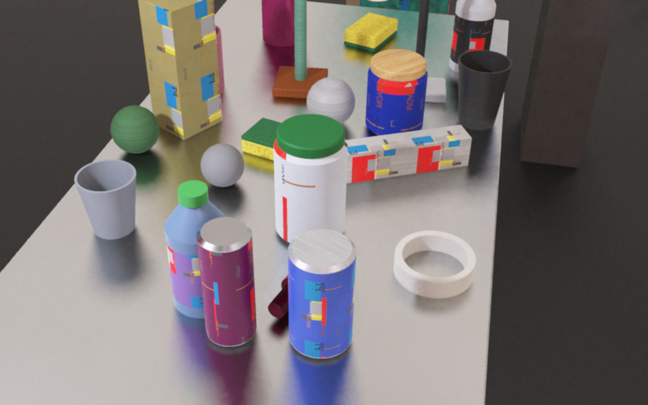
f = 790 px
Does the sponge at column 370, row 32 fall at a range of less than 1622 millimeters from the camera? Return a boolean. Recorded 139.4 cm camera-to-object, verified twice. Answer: true
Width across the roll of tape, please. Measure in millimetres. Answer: about 89 millimeters
